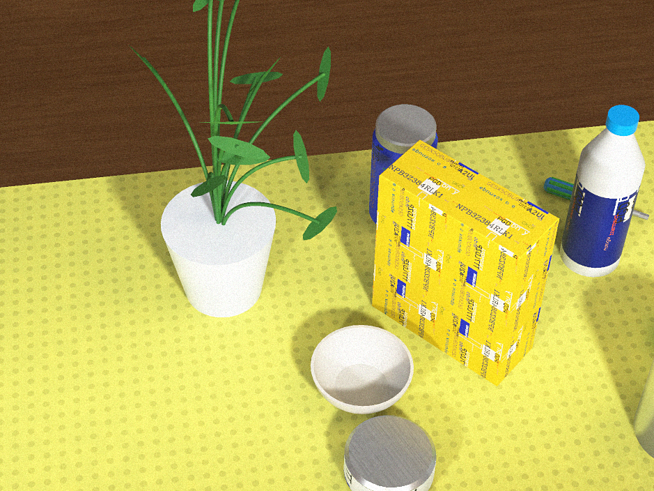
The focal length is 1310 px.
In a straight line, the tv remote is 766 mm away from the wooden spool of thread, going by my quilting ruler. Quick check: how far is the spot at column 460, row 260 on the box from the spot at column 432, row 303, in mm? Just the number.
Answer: 87
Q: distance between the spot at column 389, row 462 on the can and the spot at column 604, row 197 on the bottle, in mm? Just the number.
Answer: 344
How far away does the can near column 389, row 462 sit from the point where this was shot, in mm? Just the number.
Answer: 1199
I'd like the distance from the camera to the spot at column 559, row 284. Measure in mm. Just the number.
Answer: 1386
